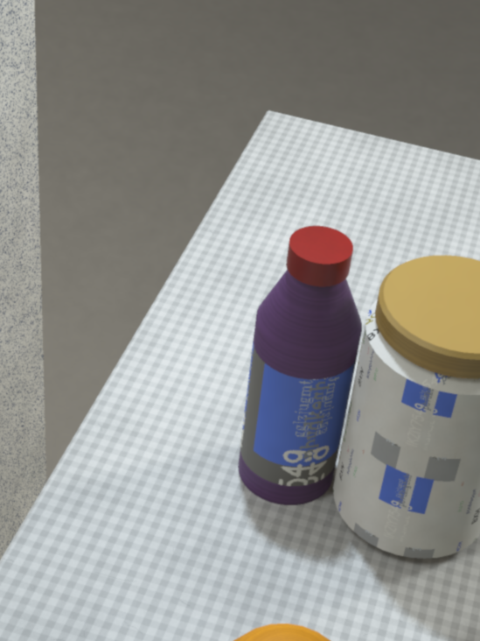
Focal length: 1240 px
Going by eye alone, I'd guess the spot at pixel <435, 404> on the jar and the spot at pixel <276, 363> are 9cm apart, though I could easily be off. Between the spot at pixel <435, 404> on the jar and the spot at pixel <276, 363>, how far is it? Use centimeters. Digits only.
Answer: 8.2
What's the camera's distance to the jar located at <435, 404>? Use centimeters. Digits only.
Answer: 55.7
